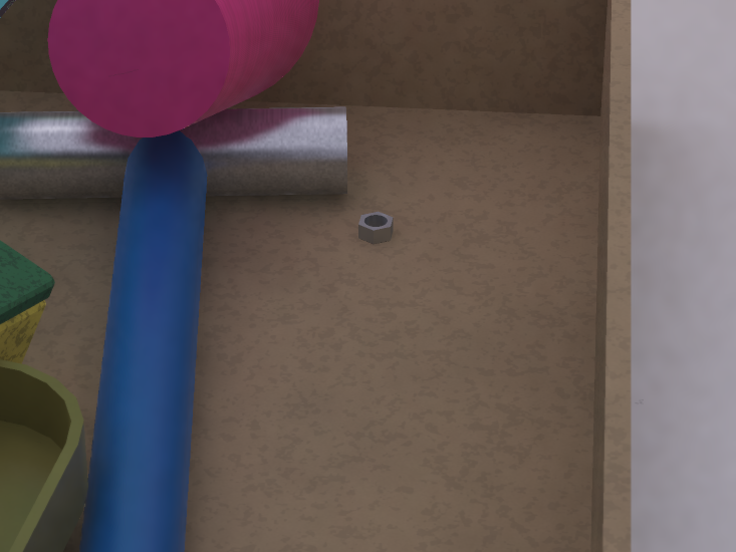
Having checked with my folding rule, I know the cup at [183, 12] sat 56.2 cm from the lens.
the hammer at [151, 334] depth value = 52.8 cm
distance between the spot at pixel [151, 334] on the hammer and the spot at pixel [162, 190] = 6.5 cm
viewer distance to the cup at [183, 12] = 56.2 cm
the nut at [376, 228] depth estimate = 60.2 cm
